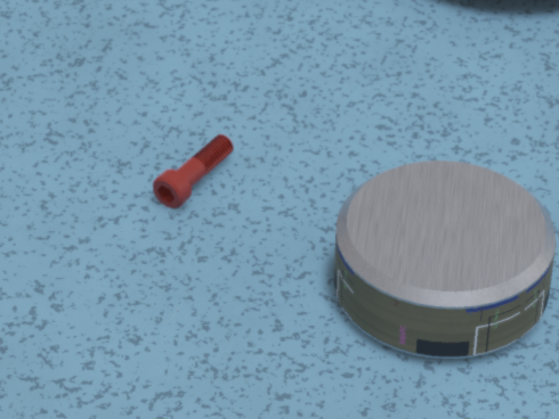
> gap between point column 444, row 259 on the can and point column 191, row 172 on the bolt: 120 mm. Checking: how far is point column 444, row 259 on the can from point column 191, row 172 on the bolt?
120 mm
